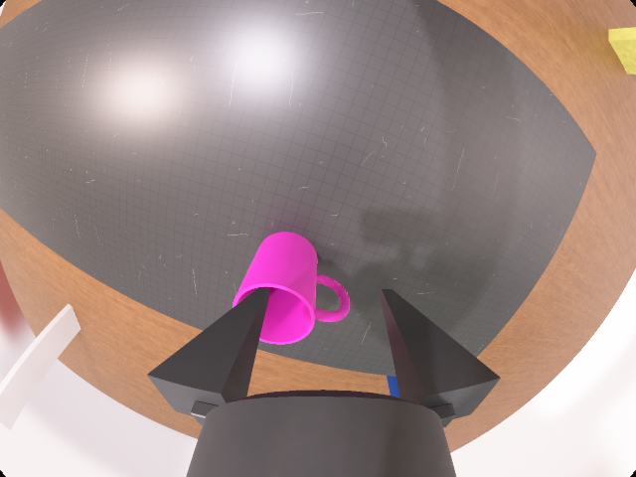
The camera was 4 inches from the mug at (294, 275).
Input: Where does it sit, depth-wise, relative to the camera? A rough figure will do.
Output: 4 inches.
